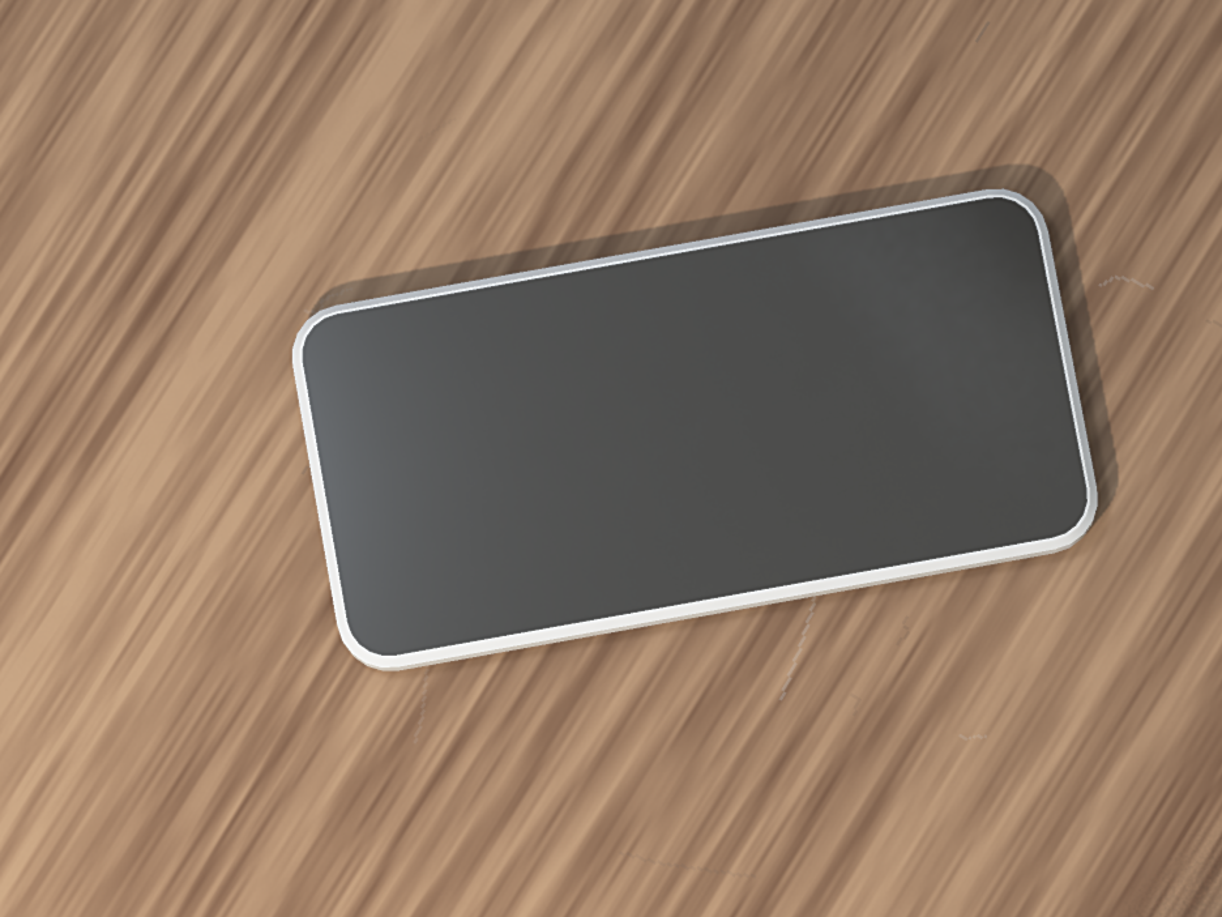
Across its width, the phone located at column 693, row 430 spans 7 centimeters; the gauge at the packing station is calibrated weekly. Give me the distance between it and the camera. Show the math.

Real size = 7.0 cm (given)
Edge pixels: (661, 247), (726, 611)
Apparent size = √((726 - 661)² + (611 - 247)²) = 370 px
Focal length ≈ 6450 px
Depth = focal length × real size / apparent size = 6450 × 7.0 / 370 = 122.0 cm
